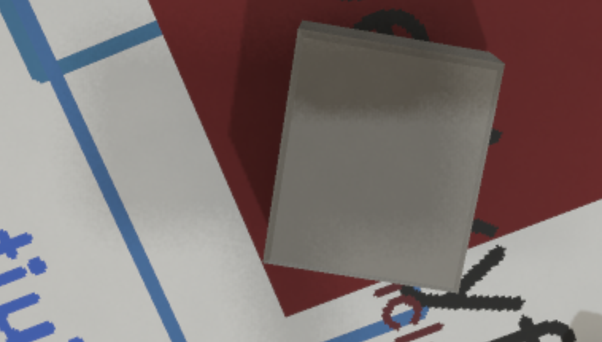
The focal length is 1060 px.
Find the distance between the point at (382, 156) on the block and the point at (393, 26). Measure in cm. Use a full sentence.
The direct distance between the point at (382, 156) on the block and the point at (393, 26) works out to 3 centimetres.
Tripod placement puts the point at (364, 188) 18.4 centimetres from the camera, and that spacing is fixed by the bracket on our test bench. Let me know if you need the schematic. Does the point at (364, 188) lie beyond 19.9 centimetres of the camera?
no
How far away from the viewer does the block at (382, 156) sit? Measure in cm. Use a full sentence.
The distance from the camera to the block at (382, 156) is 18.3 centimetres.
